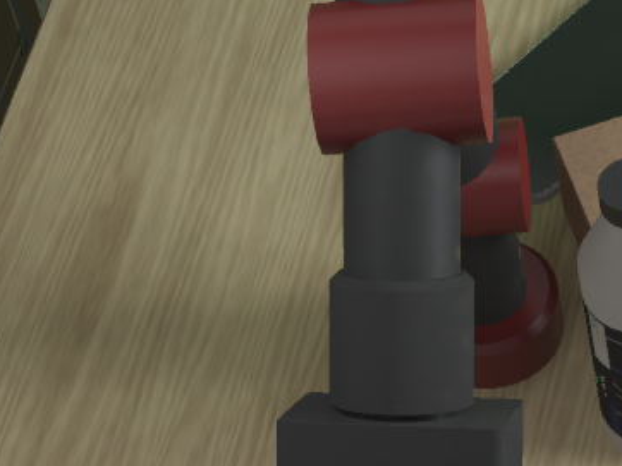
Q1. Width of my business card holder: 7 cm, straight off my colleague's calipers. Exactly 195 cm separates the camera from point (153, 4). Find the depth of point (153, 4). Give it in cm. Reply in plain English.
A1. Seen from the camera, point (153, 4) lies at a depth of 195 cm.

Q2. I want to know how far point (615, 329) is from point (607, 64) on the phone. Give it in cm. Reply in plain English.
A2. A straight line from point (607, 64) on the phone to point (615, 329) would be 27 cm long.

